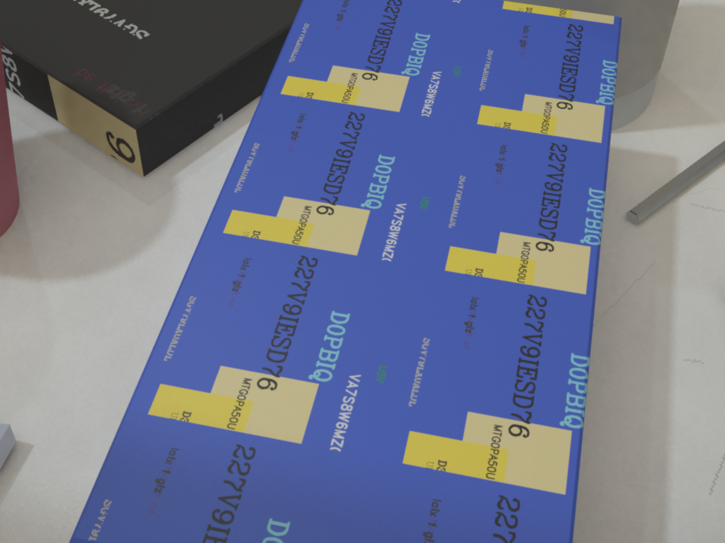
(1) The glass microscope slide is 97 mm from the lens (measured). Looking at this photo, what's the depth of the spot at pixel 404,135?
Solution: approx. 291 mm
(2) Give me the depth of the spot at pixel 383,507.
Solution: approx. 217 mm
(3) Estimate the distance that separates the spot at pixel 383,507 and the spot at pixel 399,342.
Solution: approx. 41 mm
